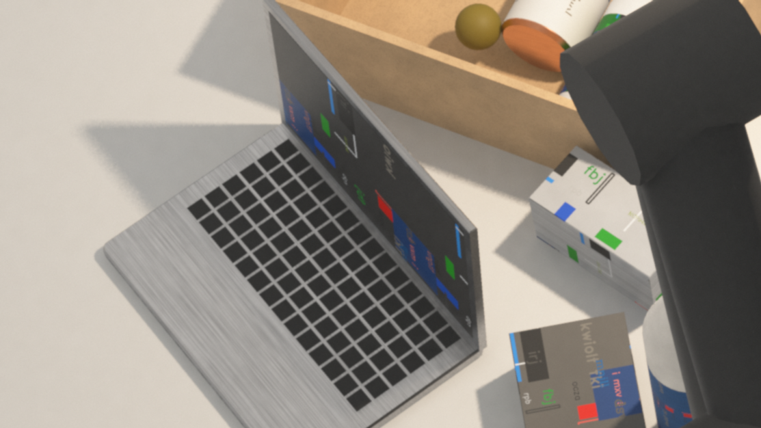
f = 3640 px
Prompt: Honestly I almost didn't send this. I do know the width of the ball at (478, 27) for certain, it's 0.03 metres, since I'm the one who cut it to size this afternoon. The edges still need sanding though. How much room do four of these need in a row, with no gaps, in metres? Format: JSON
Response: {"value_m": 0.12}

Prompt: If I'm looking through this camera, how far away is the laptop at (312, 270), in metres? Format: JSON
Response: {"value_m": 2.31}

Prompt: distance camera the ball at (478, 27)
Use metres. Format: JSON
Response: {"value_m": 2.34}

